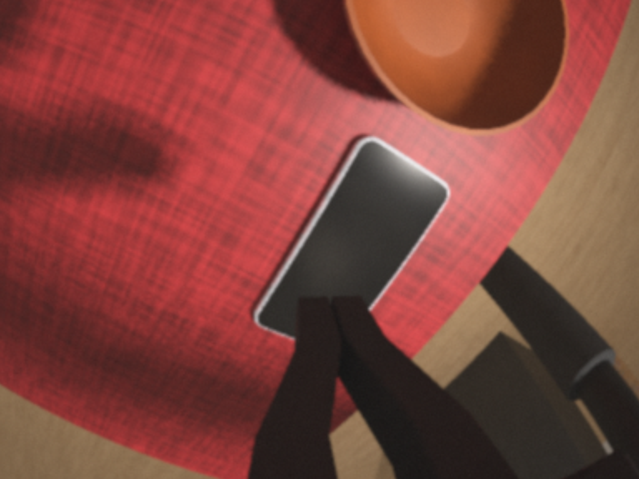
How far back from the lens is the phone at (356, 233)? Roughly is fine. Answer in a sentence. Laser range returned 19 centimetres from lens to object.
Seen from the camera, the phone at (356, 233) lies at a depth of 19 centimetres.
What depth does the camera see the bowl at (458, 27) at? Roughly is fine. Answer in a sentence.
The range from the camera to the bowl at (458, 27) is 15 centimetres.
